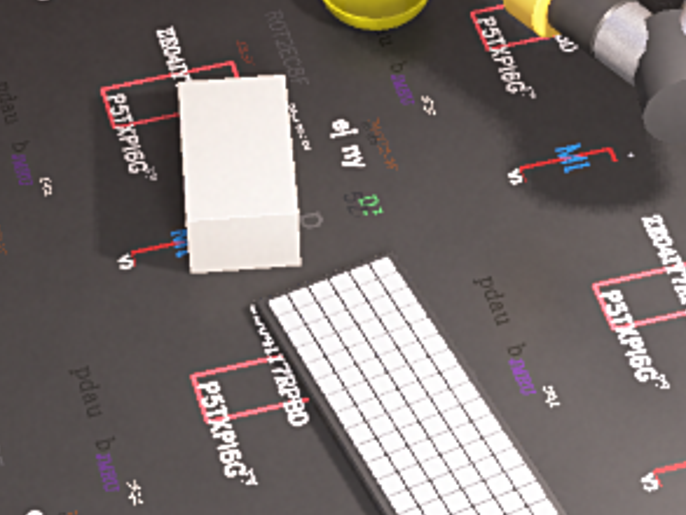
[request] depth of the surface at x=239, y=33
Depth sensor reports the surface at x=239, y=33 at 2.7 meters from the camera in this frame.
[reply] 2.7 meters
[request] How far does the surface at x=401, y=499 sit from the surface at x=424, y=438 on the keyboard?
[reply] 0.07 meters
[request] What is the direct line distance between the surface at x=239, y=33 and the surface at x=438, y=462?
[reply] 0.55 meters
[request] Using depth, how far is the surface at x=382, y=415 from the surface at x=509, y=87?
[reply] 0.41 meters
